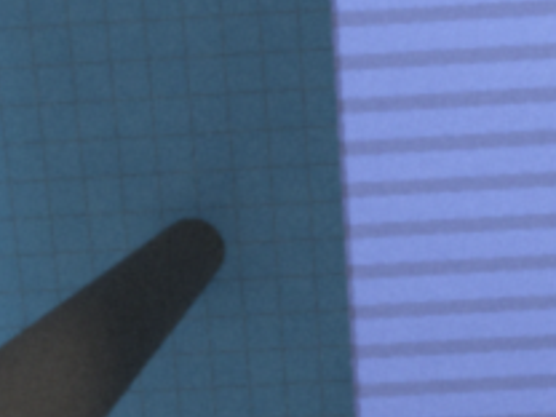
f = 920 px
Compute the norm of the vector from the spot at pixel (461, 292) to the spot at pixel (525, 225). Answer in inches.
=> approximately 1.2 in
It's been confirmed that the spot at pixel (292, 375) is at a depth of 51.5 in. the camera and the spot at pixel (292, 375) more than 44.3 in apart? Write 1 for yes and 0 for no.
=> 1
